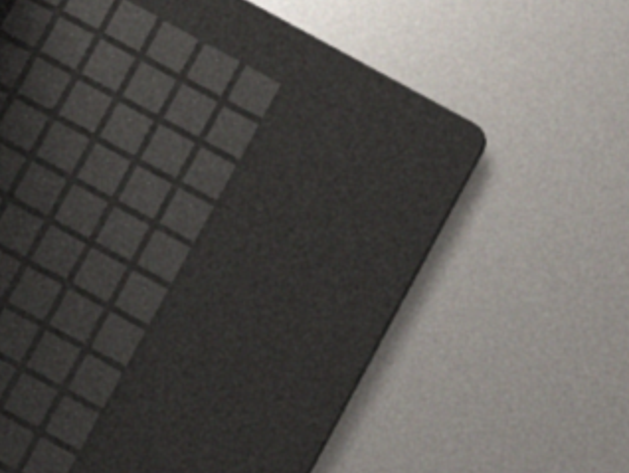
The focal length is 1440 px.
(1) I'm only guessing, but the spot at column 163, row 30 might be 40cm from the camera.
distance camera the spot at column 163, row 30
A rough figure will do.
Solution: 58cm
